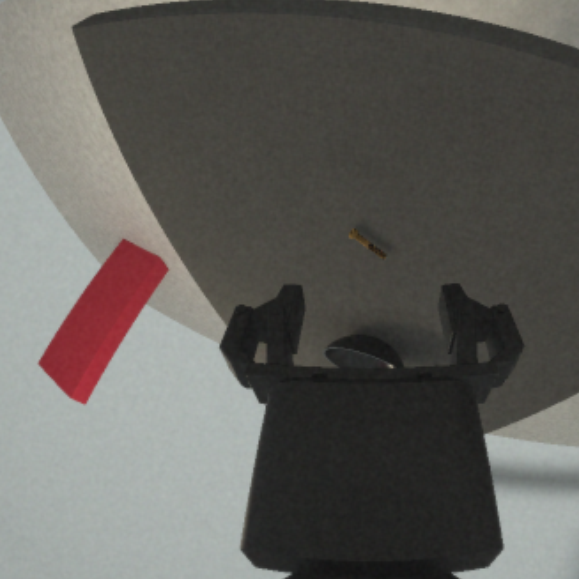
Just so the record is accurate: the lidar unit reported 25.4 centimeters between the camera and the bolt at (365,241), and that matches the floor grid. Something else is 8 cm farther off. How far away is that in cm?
33.4
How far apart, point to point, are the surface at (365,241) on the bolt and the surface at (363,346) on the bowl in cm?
16.6
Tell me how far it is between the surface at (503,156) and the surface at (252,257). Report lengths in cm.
27.6
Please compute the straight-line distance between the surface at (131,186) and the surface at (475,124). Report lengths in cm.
246.6
